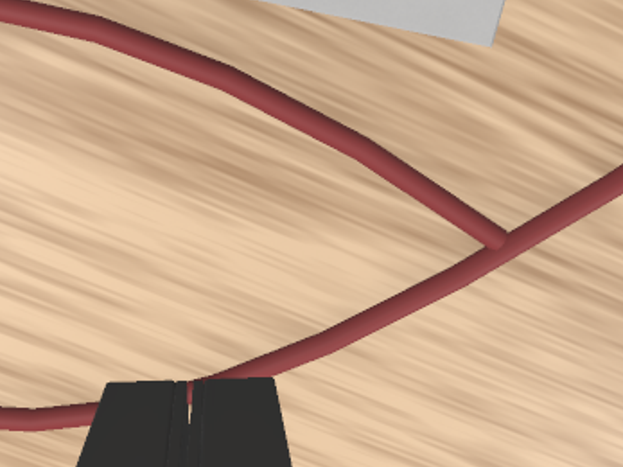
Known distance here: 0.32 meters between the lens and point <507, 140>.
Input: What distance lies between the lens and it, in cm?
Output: 32 cm
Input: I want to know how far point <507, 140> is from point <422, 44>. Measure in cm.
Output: About 4.7 cm
